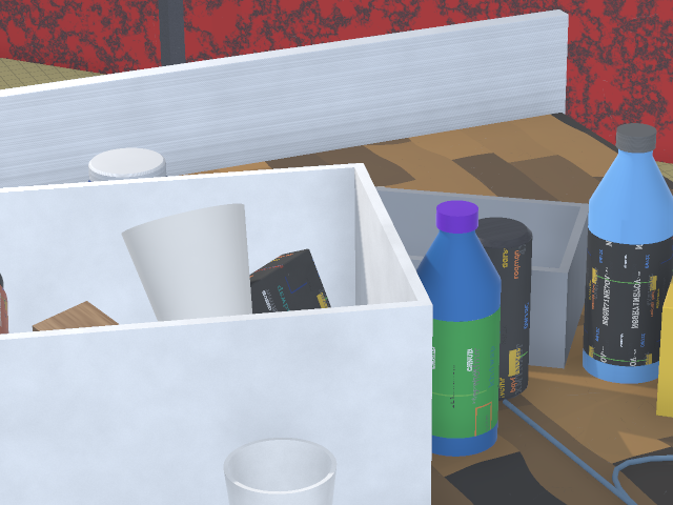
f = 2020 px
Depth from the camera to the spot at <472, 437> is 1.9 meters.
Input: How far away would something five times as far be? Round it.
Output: 9.5 meters
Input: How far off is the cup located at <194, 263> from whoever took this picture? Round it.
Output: approximately 1.8 meters
